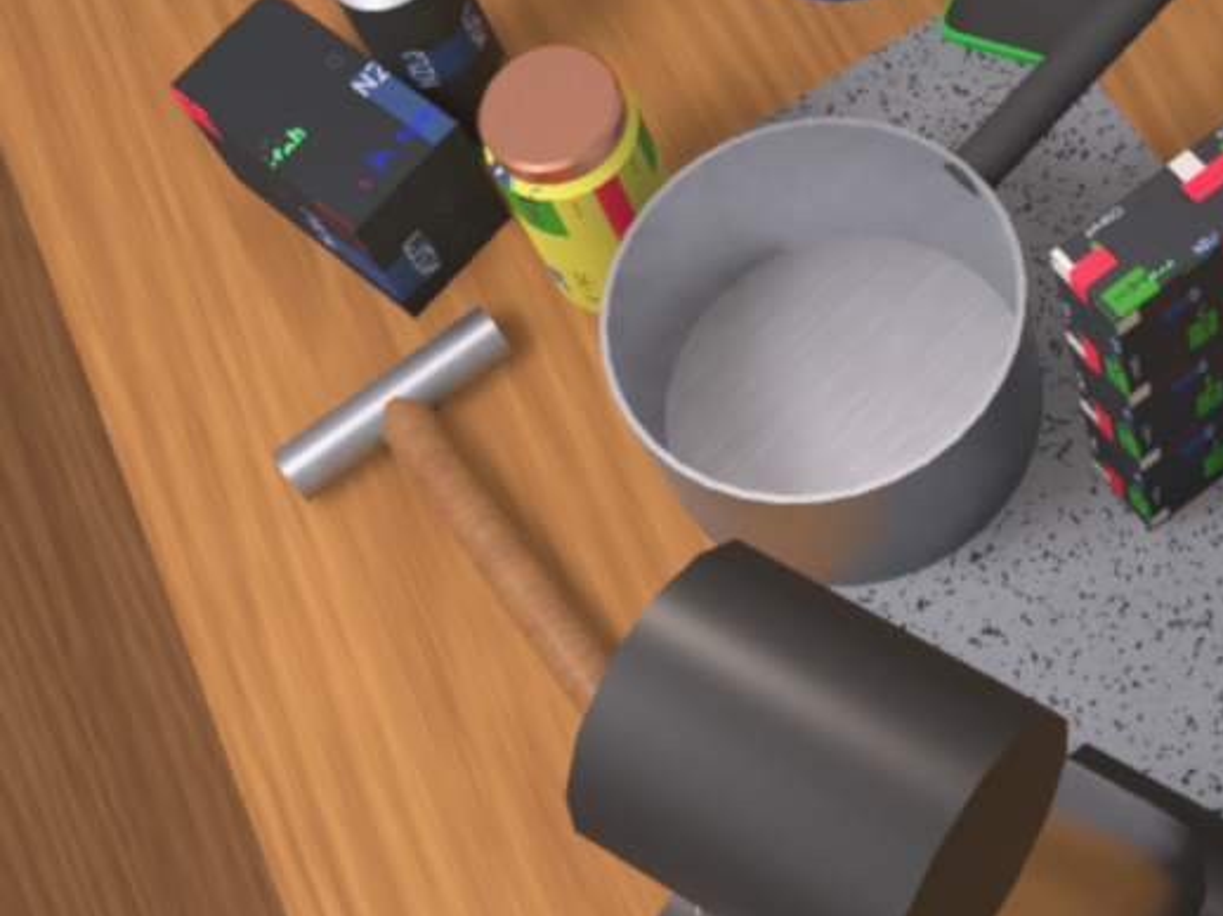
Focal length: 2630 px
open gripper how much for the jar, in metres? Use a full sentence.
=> The span of the jar from edge to edge is 0.063 m.
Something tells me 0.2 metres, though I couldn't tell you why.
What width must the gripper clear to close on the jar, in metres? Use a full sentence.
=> In reality, the jar is 0.063 m wide.
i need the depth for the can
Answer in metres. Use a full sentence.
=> The range from the camera to the can is 1.097 m.
